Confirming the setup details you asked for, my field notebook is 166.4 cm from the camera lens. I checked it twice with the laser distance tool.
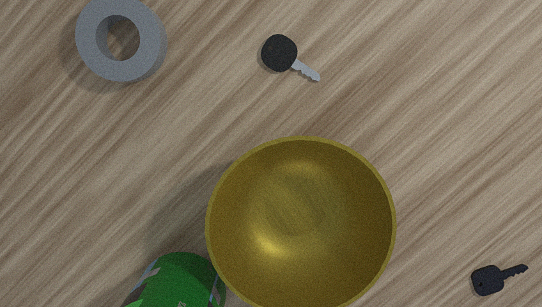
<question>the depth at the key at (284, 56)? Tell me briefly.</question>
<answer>The key at (284, 56) is at a depth of 28.1 cm.</answer>
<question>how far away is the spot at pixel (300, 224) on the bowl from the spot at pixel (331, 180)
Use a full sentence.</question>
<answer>From the spot at pixel (300, 224) on the bowl to the spot at pixel (331, 180) it is 4.6 cm.</answer>
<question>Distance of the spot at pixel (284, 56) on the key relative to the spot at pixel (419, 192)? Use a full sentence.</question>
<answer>The vector from the spot at pixel (284, 56) on the key to the spot at pixel (419, 192) has a length of 15.7 cm.</answer>
